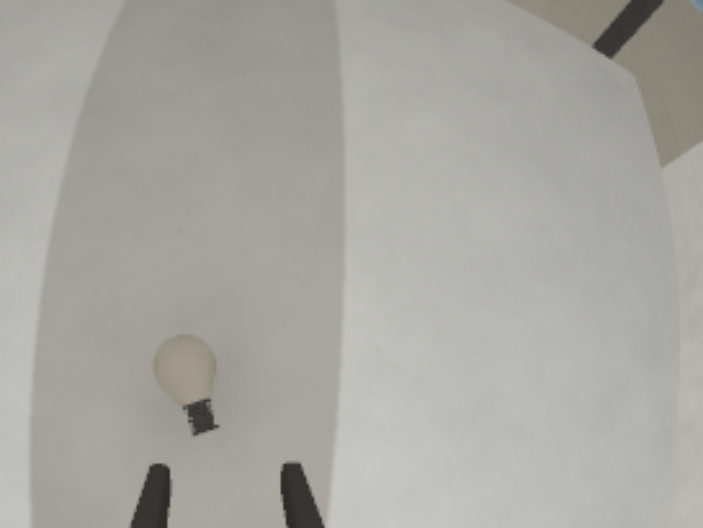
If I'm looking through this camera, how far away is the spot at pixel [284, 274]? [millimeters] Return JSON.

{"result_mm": 226}

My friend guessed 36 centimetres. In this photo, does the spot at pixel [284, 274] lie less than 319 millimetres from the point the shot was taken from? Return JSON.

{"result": true}

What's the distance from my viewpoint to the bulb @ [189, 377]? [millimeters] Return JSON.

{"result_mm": 171}

